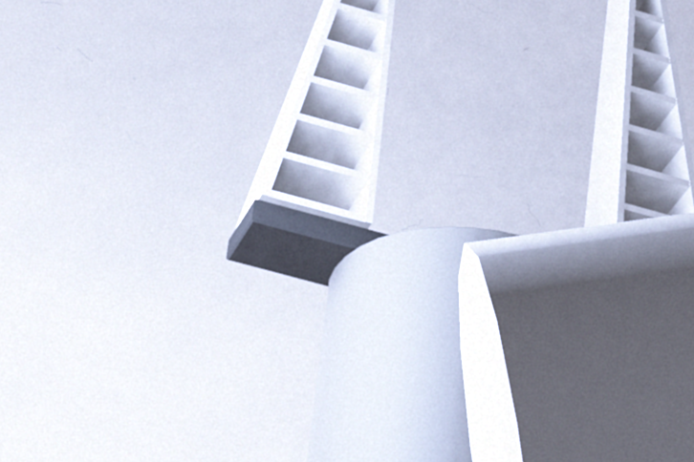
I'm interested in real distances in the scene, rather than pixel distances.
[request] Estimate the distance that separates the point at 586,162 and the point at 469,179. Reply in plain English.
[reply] The 3D distance between the point at 586,162 and the point at 469,179 comes to 1.3 inches.
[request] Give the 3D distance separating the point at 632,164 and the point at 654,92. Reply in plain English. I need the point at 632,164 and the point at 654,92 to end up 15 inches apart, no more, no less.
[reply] Measured in 3D, the distance from the point at 632,164 to the point at 654,92 is 0.8 inches.
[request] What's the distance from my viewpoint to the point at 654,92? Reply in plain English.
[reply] Measured from the camera, the point at 654,92 is 34.4 inches away.
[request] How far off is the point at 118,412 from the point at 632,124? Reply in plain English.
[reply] In the real scene, the point at 632,124 and the point at 118,412 are separated by 7.9 inches, point to point.
